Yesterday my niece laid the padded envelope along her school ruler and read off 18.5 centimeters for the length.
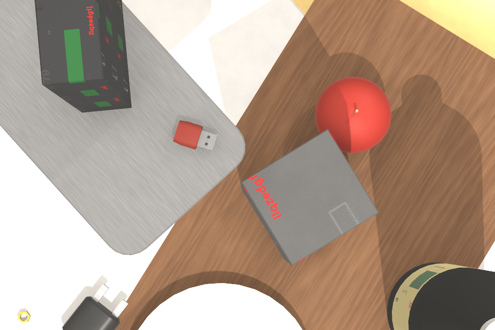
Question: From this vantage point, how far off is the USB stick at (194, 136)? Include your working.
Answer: Real size ≈ 2.9 cm
Edge pixels: (176, 130), (214, 143)
Size in the image = √((214 - 176)² + (143 - 130)²) = 40 px
Focal length ≈ 1300 px
Distance = focal length · real size / size in the image = 1300 · 2.9 / 40 = 94.2 cm
